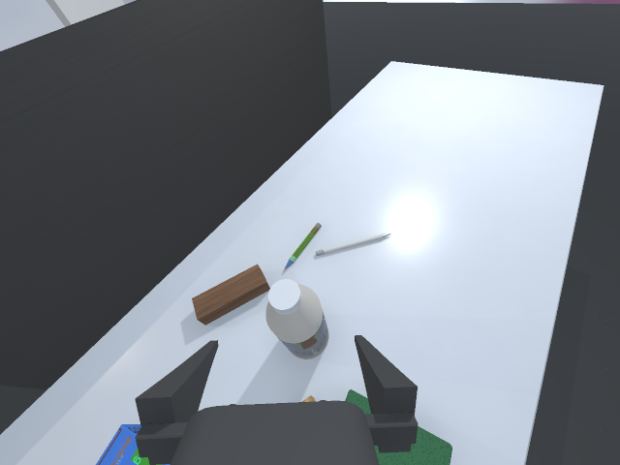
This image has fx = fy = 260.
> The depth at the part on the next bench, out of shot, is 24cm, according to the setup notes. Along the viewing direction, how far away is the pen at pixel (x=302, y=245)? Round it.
Around 42cm.
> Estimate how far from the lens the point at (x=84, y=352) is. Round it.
Approximately 64cm.
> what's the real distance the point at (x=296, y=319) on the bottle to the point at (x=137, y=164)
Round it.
Roughly 54cm.
